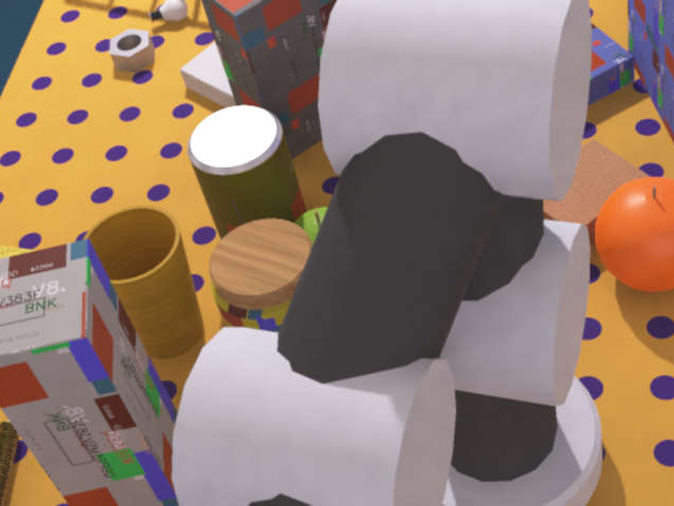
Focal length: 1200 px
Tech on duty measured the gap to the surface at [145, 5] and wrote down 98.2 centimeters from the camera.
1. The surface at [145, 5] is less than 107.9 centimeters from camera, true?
Yes
